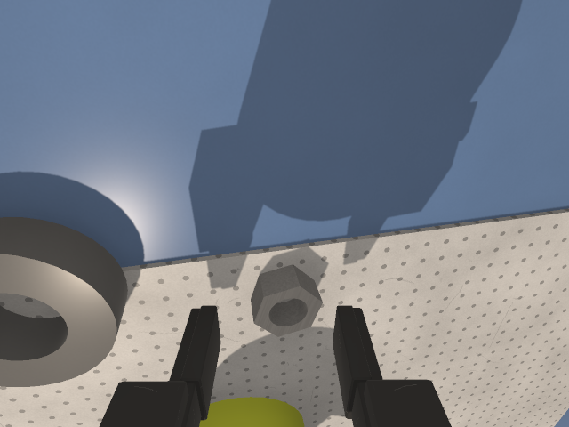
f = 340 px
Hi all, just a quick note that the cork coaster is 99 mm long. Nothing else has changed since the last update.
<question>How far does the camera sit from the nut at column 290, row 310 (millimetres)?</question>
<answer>149 mm</answer>
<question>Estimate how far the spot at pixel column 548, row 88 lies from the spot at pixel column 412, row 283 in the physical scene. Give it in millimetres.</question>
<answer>97 mm</answer>
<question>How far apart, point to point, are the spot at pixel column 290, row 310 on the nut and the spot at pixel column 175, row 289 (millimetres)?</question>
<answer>50 mm</answer>
